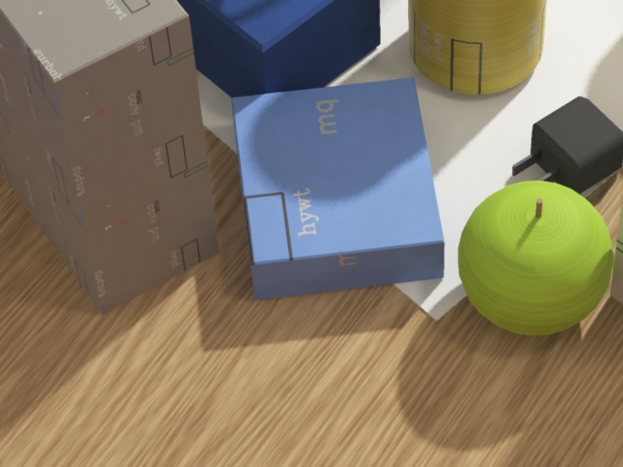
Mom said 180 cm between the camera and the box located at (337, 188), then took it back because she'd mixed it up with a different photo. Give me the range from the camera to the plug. 94 cm
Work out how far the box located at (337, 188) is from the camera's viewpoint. 92.5 cm
